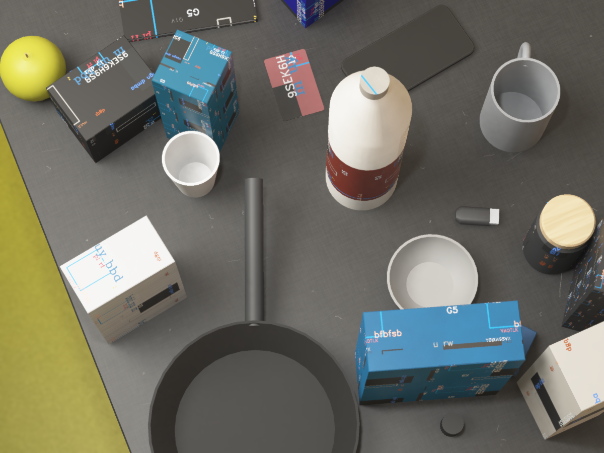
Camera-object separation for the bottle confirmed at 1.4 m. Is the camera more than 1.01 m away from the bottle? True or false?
true
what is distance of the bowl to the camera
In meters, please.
1.6
